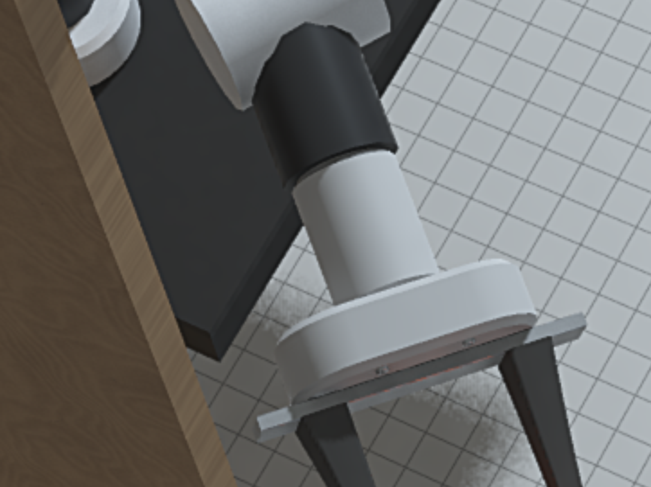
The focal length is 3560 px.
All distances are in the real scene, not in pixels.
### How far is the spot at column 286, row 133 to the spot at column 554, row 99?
1.3 m.

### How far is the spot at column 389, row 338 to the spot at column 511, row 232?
1.3 m.

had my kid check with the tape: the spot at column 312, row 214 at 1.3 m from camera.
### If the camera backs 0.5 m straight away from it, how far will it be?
1.8 m.

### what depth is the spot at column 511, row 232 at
2.6 m.

